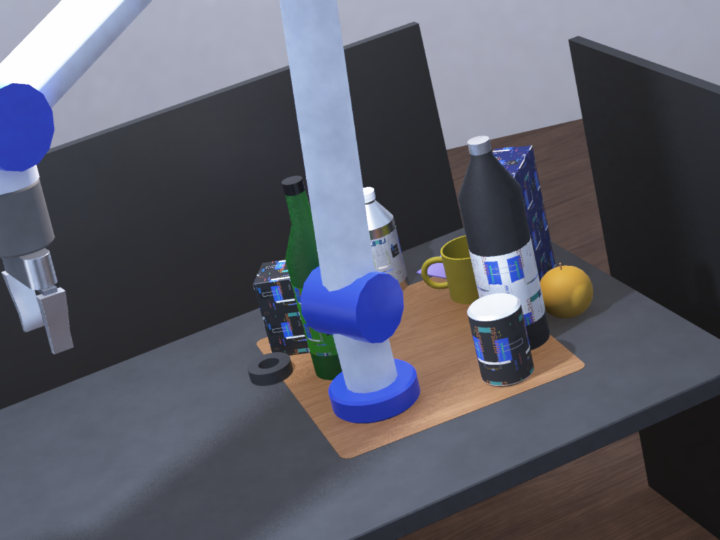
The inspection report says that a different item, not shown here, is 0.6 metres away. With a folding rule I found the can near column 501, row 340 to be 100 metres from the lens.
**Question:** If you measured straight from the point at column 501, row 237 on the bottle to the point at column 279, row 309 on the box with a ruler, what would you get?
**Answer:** Roughly 0.38 metres.

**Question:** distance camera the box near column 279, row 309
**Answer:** Roughly 2.47 metres.

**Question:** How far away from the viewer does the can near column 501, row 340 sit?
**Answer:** It looks closer to 2.24 metres, so I'd double-check that 100 metres.

